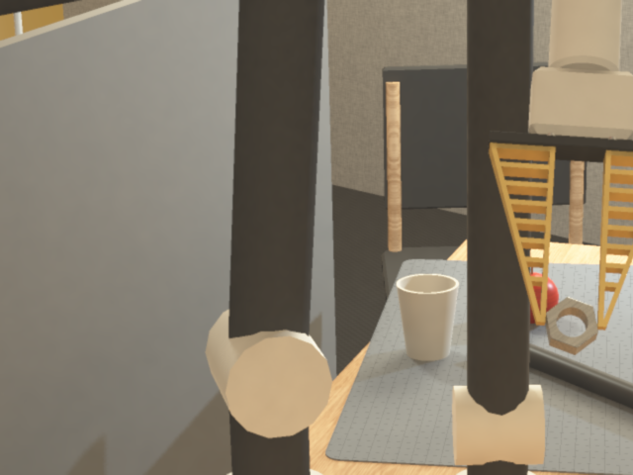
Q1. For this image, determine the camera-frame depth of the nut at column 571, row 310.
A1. 88.4 cm

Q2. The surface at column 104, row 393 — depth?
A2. 172.4 cm

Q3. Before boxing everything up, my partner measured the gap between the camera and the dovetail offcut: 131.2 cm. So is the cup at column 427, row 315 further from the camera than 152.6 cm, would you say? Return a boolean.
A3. true

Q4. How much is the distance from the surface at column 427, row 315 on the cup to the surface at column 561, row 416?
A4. 21 cm

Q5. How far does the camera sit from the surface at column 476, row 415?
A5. 139.2 cm

